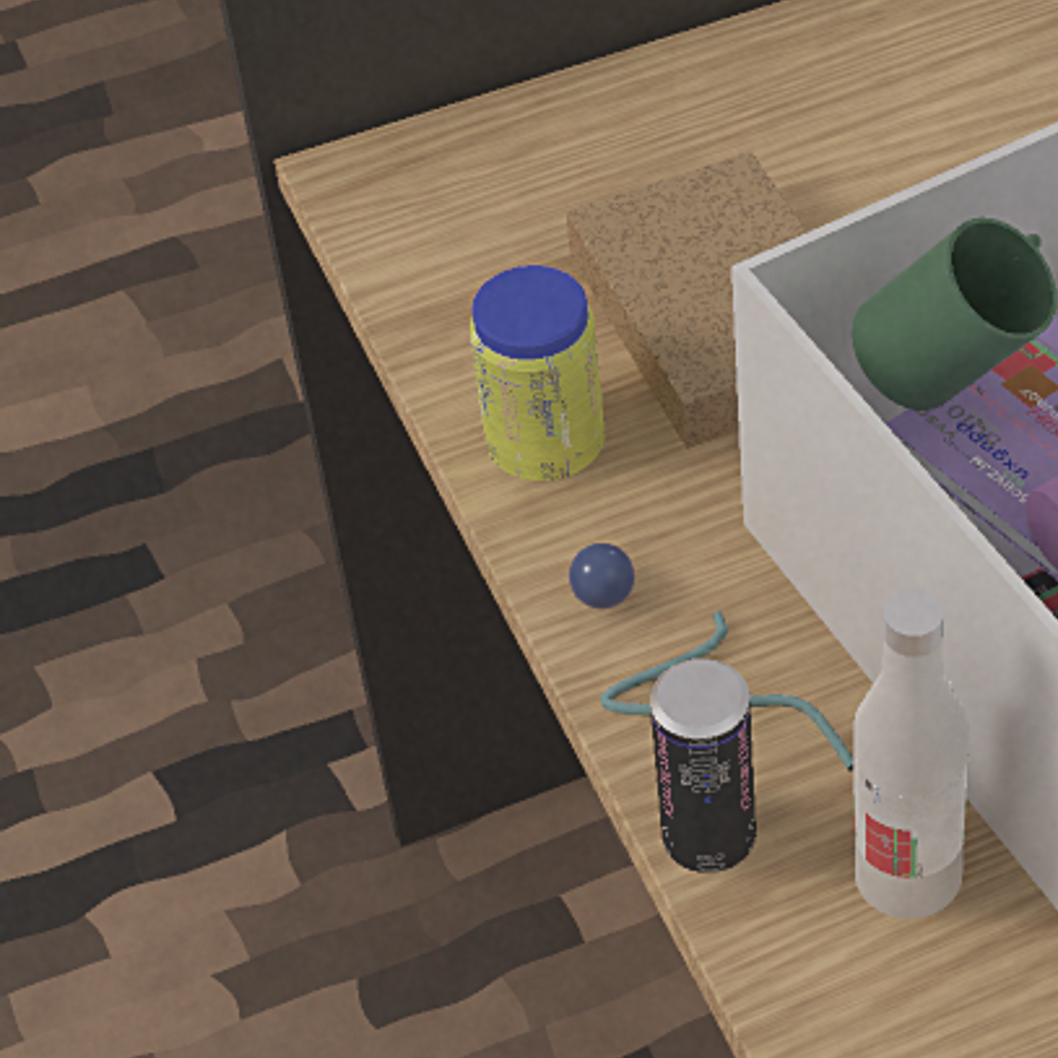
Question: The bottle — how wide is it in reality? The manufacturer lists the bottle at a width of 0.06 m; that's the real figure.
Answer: 0.06 m

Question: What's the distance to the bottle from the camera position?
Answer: approximately 1.61 m

